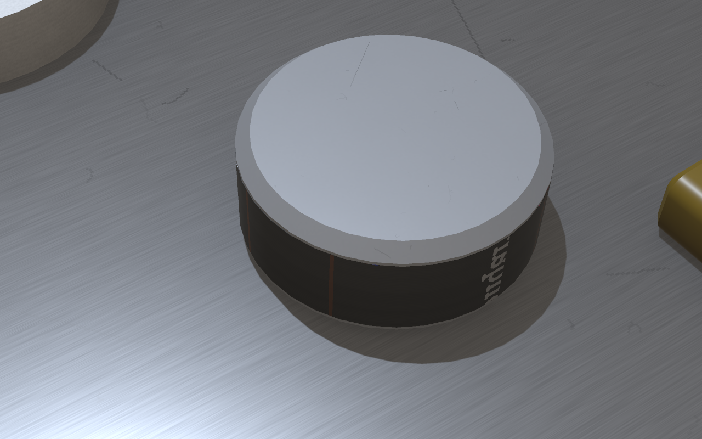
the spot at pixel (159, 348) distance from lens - 11.9 inches
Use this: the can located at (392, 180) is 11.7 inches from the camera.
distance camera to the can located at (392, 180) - 11.7 inches
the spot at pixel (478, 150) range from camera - 12 inches
